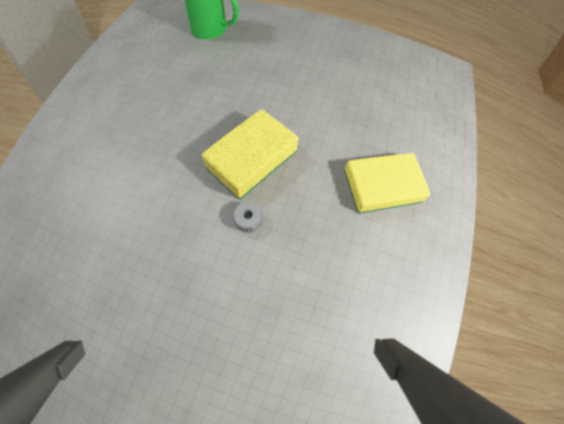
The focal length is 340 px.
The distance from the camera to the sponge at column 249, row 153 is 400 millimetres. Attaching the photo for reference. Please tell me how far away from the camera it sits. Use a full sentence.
The depth of the sponge at column 249, row 153 is 400 millimetres.

